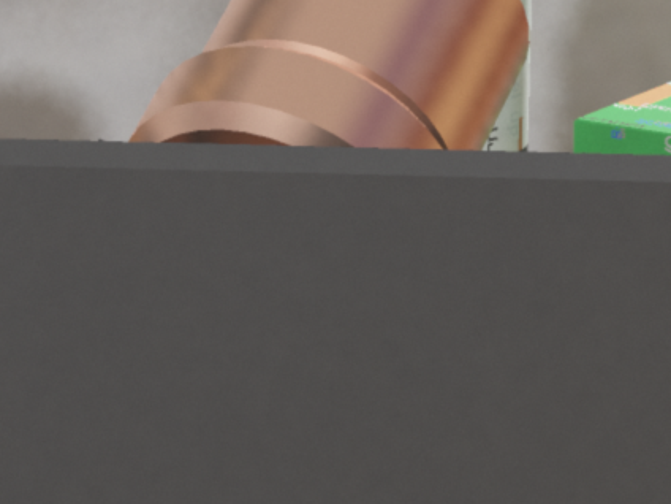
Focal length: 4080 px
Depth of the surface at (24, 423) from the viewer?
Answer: 74.9 cm
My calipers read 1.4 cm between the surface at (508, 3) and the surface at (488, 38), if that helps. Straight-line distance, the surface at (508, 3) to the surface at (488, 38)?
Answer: 1.4 cm
